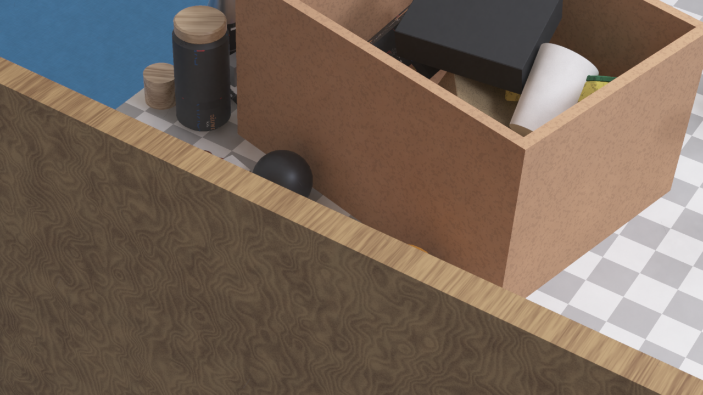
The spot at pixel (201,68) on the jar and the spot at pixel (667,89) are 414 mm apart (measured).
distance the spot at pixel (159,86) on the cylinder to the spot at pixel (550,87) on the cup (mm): 384
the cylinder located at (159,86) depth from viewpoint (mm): 1258
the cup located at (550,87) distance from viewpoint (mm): 1102
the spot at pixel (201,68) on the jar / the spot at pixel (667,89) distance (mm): 414
